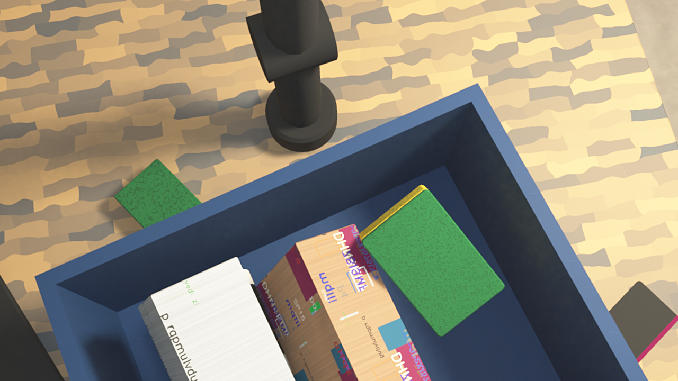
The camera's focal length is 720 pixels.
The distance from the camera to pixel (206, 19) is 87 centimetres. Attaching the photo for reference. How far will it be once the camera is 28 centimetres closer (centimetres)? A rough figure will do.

That would be 59 centimetres.

